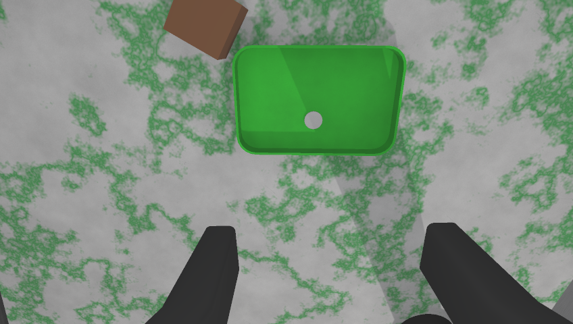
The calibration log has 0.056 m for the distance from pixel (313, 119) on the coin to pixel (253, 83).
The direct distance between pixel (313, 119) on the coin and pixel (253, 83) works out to 0.056 m.
